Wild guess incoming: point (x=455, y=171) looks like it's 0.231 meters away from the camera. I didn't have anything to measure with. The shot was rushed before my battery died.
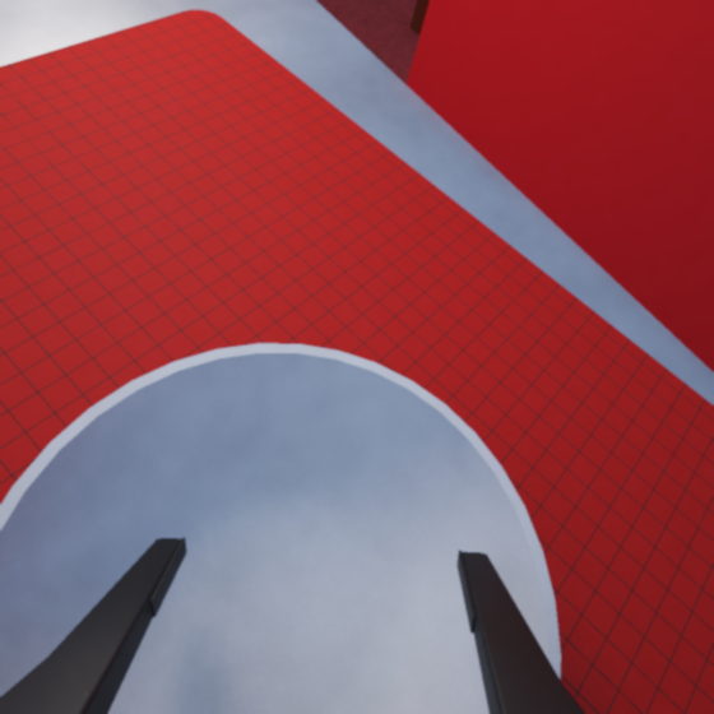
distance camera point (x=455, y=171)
0.248 meters
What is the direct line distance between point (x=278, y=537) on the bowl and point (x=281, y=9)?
0.294 meters
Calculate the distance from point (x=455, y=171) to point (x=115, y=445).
0.2 meters
